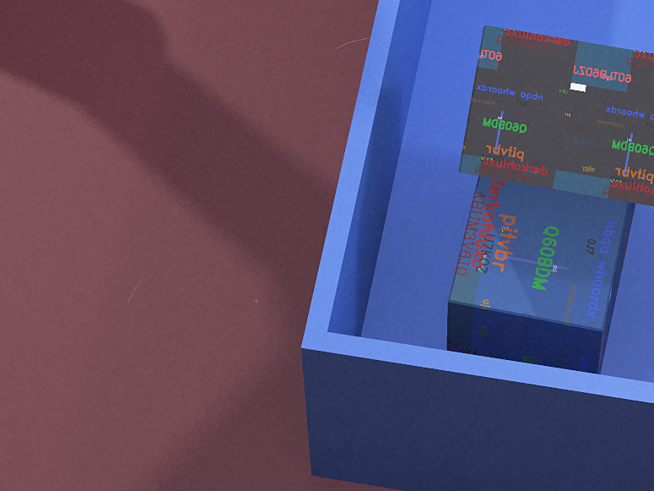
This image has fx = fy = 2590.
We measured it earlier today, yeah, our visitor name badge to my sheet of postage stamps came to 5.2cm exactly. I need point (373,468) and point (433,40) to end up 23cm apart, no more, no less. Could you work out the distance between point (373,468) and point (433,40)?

23.8cm

